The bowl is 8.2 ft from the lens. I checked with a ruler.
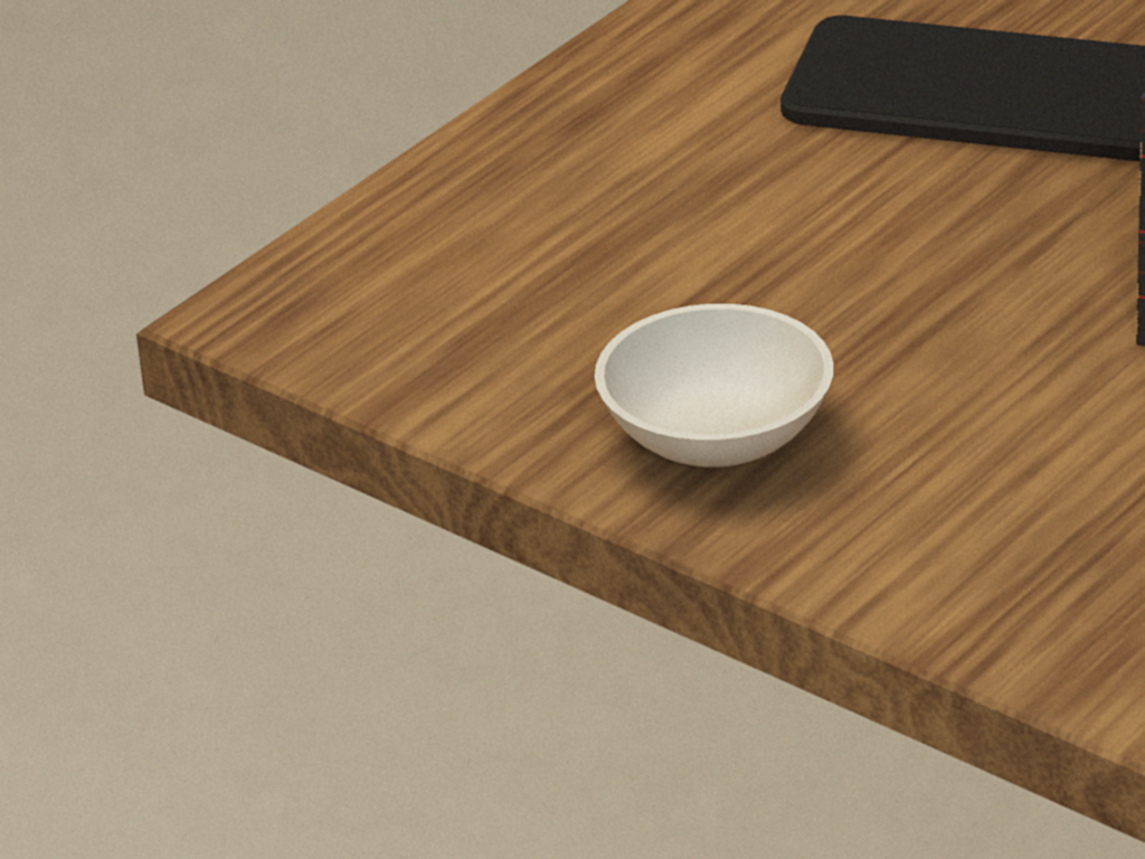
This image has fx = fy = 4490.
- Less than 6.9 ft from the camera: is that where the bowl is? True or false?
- false
